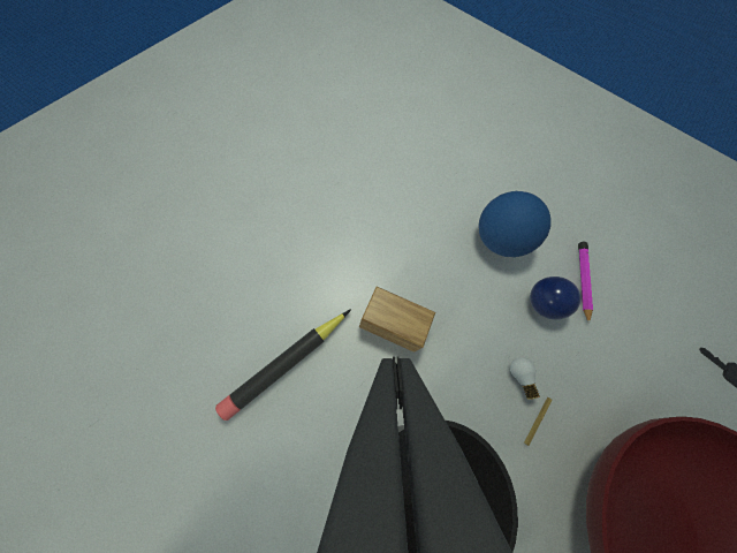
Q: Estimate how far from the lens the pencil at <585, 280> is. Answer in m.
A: 0.321 m
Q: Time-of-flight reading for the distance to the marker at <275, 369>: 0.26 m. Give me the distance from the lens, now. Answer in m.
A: 0.26 m
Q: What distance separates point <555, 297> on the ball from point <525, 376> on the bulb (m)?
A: 0.079 m
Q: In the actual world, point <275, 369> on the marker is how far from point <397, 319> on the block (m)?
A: 0.115 m
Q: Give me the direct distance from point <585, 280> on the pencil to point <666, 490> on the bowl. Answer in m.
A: 0.197 m
